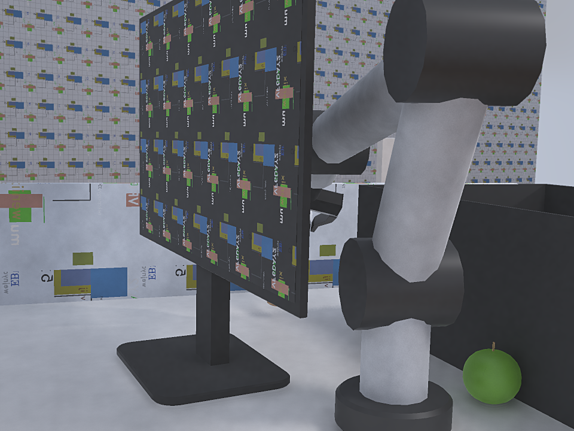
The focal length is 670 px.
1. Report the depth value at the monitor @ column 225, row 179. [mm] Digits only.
752
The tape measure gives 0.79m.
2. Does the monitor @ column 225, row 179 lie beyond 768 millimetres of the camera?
Yes.
